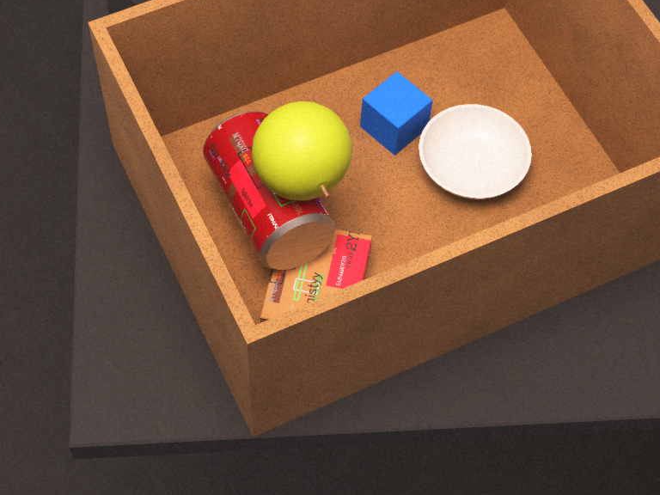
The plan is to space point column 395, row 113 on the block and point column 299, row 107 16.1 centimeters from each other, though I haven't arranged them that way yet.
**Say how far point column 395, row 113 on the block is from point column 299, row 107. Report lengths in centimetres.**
Approx. 16.5 centimeters.

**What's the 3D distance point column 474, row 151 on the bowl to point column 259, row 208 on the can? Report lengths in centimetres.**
Approx. 22.9 centimeters.

